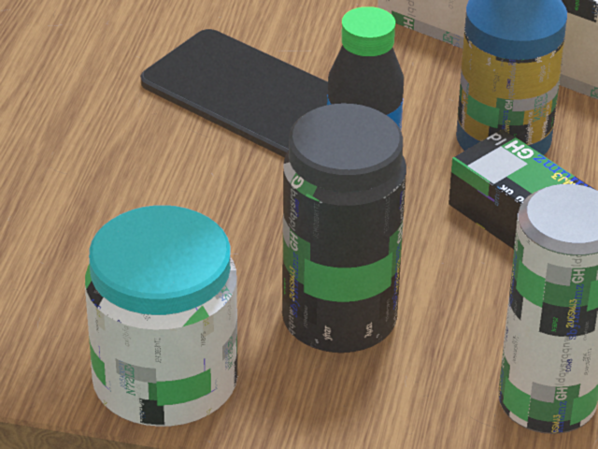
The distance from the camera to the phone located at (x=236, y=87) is 125.6 cm.
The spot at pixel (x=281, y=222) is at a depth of 116.9 cm.
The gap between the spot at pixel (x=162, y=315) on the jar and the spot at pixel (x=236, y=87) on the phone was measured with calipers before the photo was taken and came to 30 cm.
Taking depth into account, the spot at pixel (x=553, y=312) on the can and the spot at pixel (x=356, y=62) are 20.8 cm apart.
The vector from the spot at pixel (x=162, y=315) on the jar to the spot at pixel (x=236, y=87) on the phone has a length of 30 cm.
